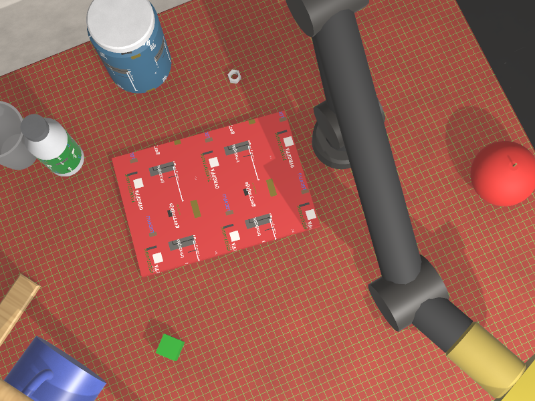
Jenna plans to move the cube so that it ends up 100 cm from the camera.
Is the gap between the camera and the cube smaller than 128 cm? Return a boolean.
true

